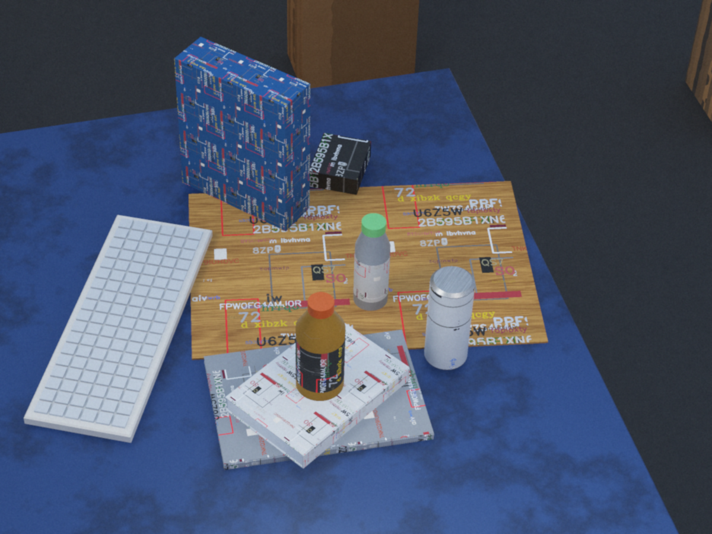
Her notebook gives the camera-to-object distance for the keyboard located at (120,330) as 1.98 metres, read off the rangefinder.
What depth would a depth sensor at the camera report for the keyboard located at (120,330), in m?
1.98 metres

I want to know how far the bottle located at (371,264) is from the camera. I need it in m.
1.98 metres

